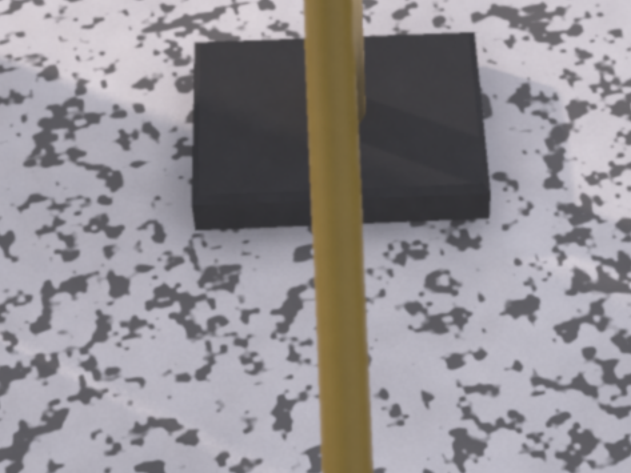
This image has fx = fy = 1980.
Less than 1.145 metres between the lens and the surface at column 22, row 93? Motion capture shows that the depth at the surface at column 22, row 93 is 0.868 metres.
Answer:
yep
